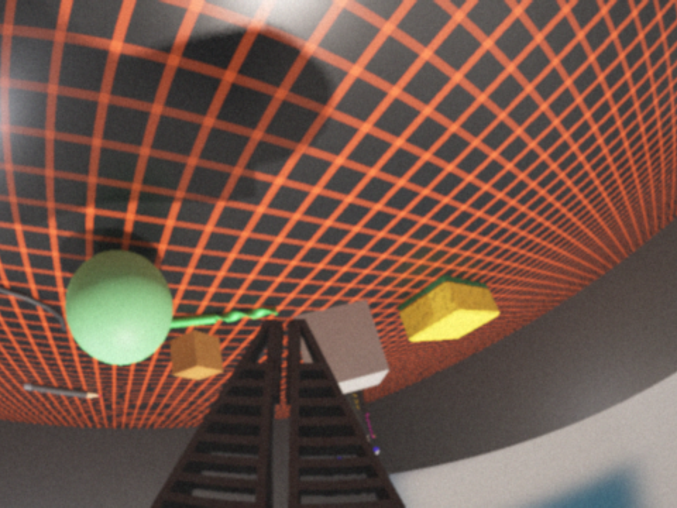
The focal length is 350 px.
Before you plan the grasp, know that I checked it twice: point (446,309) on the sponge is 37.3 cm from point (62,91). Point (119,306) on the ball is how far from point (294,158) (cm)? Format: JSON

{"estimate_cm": 12.6}

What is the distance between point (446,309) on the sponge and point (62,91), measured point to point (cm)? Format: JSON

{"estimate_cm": 37.3}

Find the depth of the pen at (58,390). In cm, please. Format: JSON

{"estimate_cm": 39.2}

